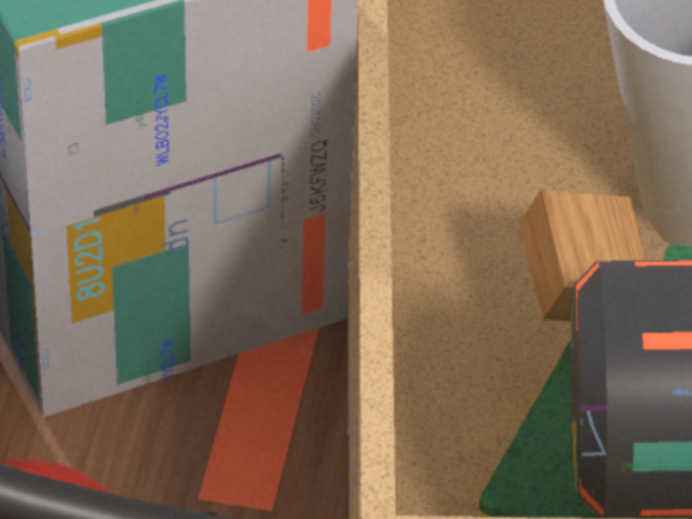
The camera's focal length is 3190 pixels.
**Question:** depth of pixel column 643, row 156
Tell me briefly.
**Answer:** Maybe 101.7 cm.

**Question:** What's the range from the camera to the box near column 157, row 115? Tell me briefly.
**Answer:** Its depth is about 92.3 cm.

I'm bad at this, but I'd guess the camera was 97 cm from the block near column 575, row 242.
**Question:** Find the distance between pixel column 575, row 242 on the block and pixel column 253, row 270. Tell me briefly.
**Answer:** The distance is about 10.2 cm.

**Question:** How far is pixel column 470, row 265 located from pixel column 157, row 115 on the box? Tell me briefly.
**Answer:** Just about 15.4 cm.

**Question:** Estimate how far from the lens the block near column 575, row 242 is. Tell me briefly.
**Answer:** Somewhere near 96.2 cm.

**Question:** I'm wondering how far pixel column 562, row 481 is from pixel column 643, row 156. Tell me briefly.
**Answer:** ~13.2 cm

